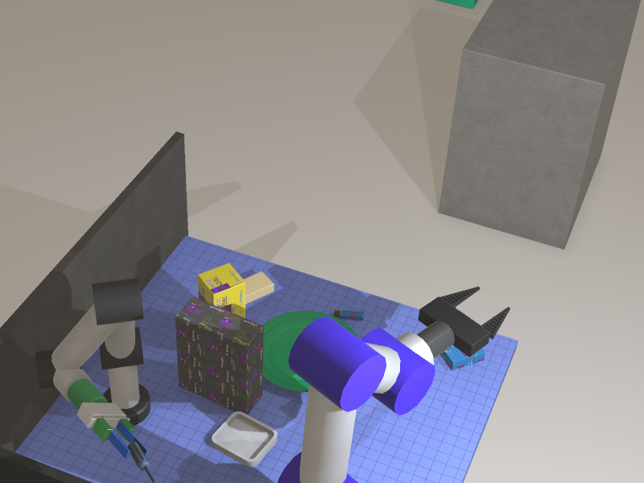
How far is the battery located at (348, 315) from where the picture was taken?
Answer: 255 cm.
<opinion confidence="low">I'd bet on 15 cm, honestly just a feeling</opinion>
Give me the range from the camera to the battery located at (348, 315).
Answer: 255 cm.
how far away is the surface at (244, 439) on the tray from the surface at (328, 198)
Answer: 187 cm.
